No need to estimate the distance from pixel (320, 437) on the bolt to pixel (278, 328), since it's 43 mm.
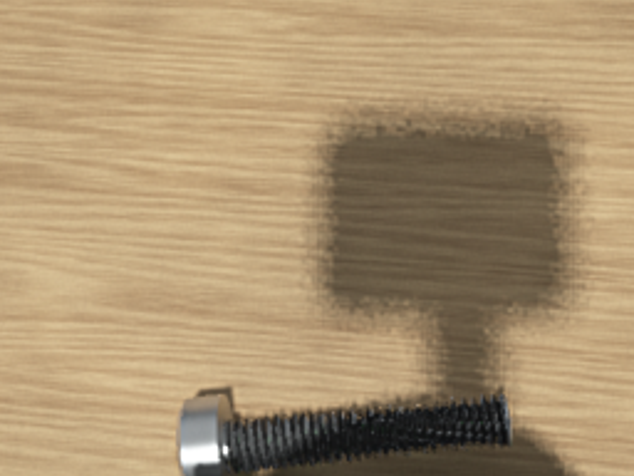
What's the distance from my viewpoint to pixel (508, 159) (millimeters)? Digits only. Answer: 318
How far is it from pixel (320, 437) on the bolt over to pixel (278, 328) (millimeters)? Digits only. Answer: 43
